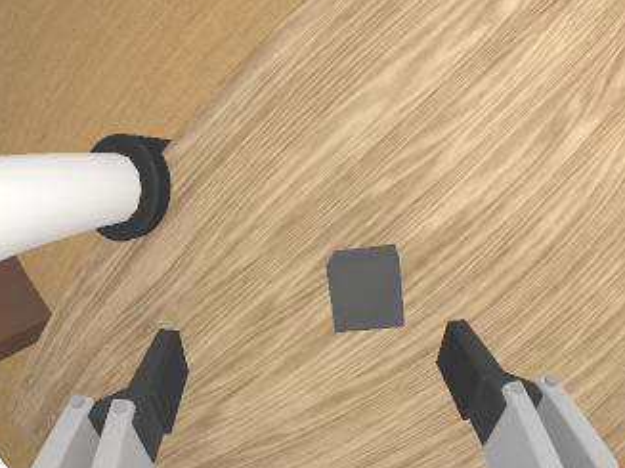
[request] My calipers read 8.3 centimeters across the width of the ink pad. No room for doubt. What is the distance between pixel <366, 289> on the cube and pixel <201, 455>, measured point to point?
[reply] about 27 centimeters
